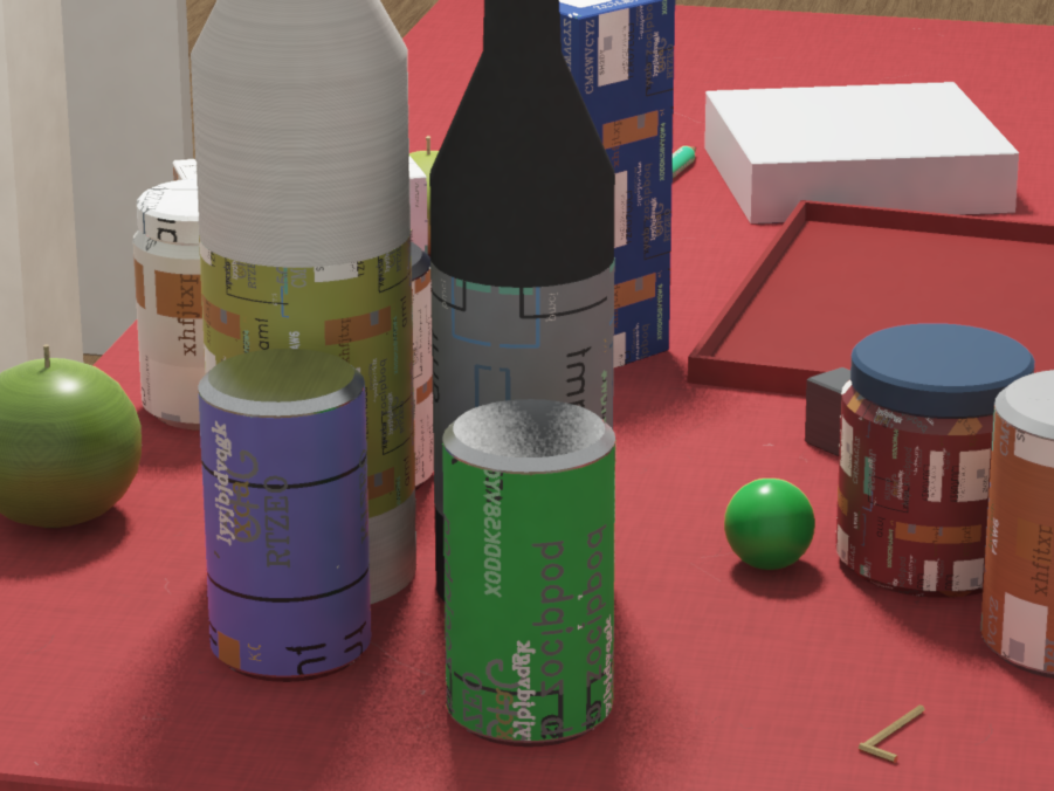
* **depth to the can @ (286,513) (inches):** 46.7
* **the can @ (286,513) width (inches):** 2.5
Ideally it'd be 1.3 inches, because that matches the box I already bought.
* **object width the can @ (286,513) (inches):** 2.5
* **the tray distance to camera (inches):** 64.4
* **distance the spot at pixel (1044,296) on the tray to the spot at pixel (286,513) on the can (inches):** 23.1
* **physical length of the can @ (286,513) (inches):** 5.3
